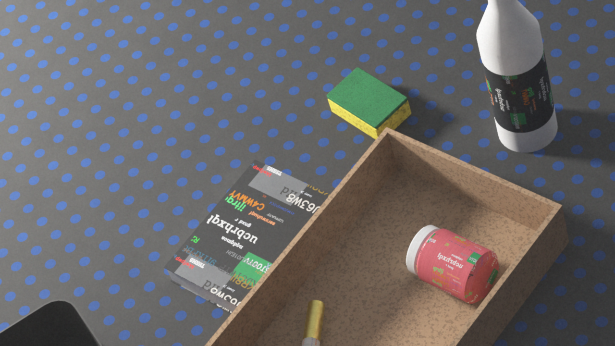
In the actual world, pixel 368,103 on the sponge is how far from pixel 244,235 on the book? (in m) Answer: 0.25
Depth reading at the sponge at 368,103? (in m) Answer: 2.34
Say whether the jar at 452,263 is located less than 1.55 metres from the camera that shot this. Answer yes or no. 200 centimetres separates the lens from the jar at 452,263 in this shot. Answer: no
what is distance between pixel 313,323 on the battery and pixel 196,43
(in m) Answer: 0.51
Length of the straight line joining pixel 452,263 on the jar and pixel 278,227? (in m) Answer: 0.24
